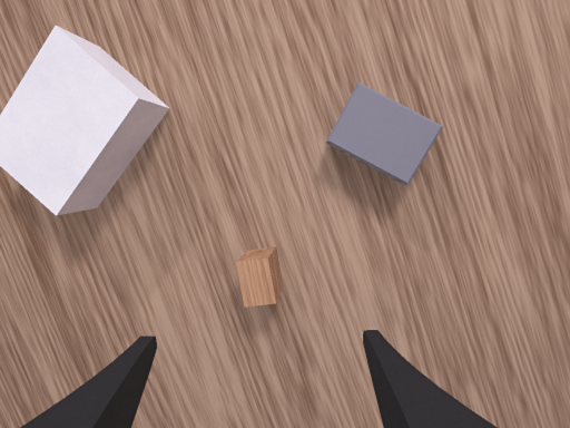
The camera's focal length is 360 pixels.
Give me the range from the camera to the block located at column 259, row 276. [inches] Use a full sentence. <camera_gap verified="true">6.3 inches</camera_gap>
The depth at the block located at column 259, row 276 is 6.3 inches.
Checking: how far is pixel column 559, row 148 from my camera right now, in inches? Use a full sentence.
Pixel column 559, row 148 sits 6.1 inches from the camera.
